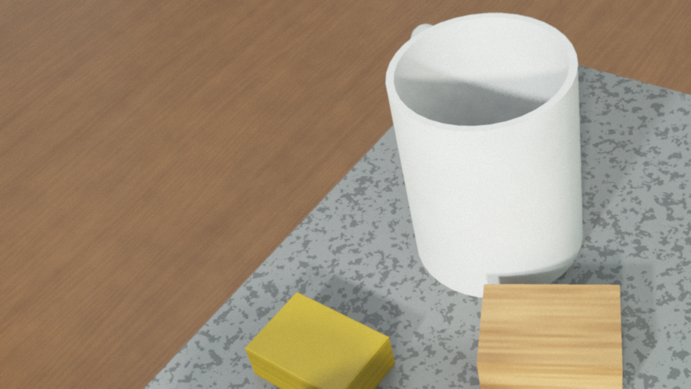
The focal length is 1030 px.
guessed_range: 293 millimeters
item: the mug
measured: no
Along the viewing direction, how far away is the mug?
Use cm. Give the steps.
Physical size ≈ 7.0 cm
Edge pixels: (402, 170), (579, 136)
Size in pixels = √((579 - 402)² + (170 - 136)²) = 180 px
Depth = focal length · physical size / size in pixels = 1030 · 7.0 / 180 = 40.1 cm
